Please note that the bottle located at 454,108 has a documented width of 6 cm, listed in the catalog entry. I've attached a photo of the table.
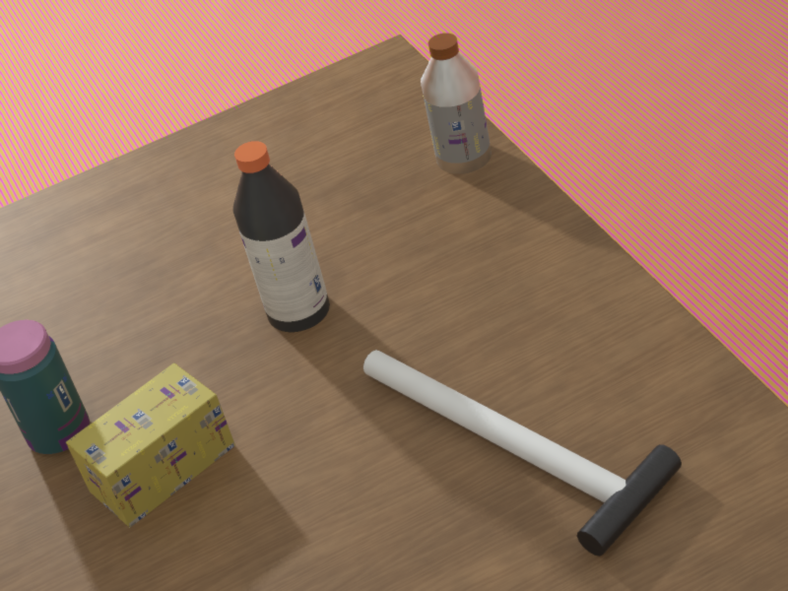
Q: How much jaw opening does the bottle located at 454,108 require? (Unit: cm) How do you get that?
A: Physical size = 6.0 cm (given)
There's nothing to calculate: the width is 6.0 cm.
